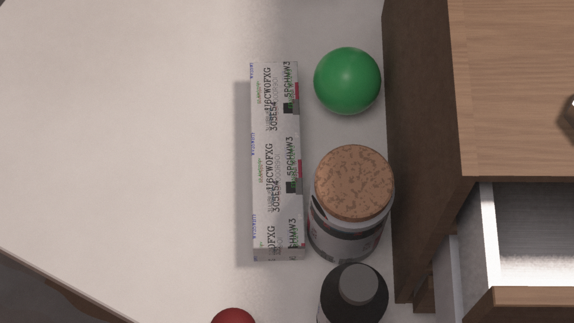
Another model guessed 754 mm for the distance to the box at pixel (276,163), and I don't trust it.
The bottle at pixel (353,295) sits 651 mm from the camera.
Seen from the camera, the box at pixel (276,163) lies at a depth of 786 mm.
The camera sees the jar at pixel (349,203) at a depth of 676 mm.
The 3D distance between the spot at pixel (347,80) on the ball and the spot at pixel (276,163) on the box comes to 102 mm.
